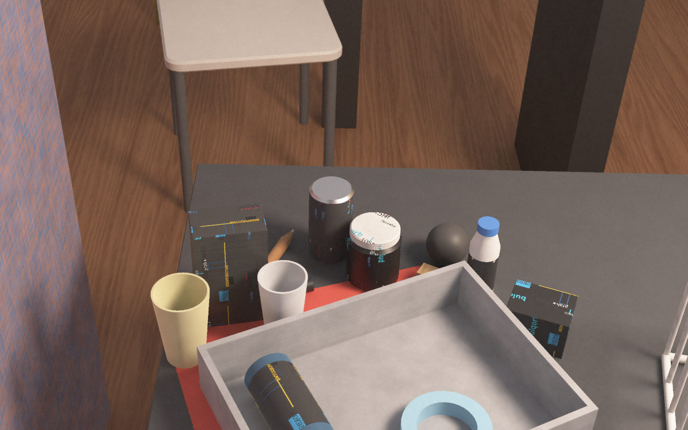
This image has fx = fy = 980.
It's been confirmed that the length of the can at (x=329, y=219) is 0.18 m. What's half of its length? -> 0.09 m
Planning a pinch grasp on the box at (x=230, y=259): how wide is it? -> around 0.14 m
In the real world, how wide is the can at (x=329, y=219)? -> around 0.09 m
